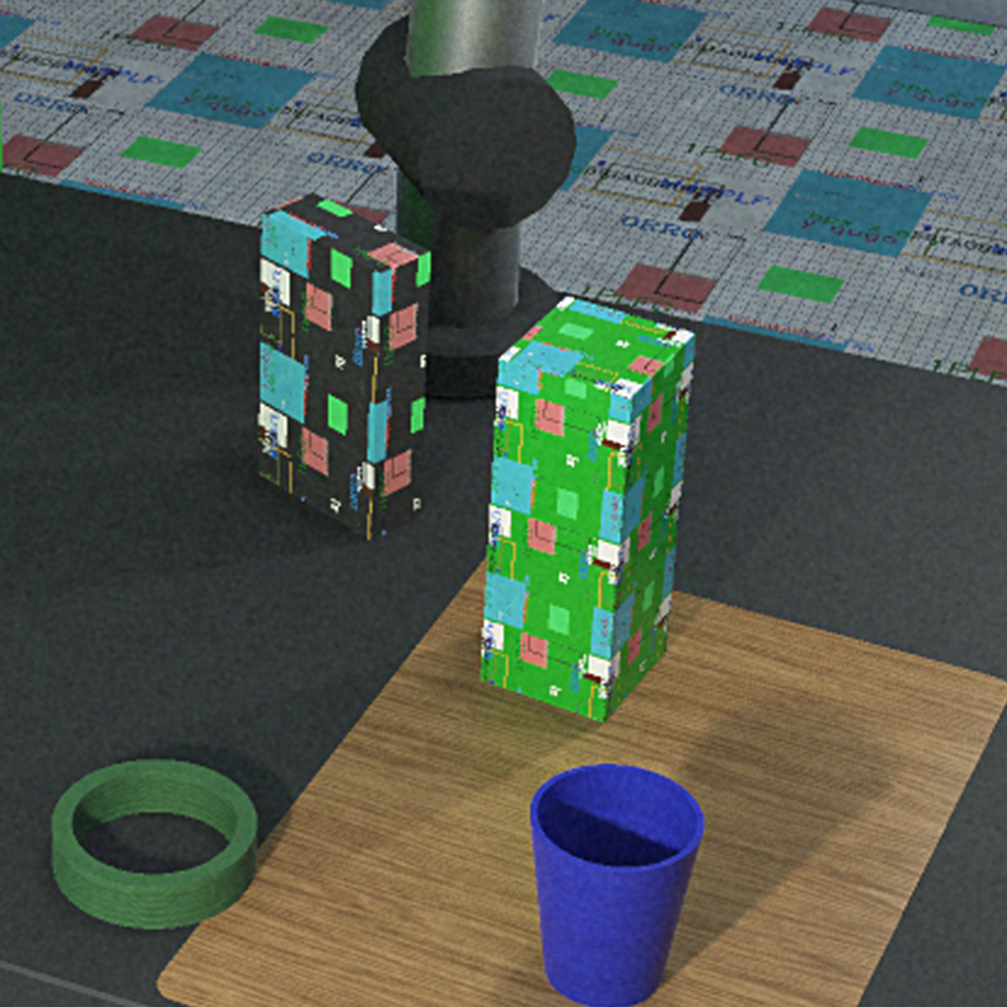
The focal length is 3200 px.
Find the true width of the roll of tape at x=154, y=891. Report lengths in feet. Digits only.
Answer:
0.3
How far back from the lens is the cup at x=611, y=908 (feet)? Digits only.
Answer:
4.5
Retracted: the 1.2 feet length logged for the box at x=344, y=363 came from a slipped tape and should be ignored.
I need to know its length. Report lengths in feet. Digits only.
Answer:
0.6
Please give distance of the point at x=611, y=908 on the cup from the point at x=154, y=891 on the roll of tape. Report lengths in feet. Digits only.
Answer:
0.7
